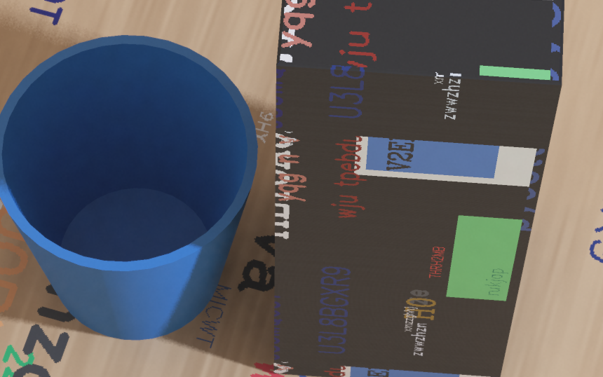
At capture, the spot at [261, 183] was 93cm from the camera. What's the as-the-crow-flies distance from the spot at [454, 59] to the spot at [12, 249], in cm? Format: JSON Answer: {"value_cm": 26.3}
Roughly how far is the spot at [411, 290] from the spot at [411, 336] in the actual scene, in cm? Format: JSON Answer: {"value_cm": 3.7}
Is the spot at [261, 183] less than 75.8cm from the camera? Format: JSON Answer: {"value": false}
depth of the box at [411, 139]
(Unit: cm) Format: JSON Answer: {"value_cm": 73.5}
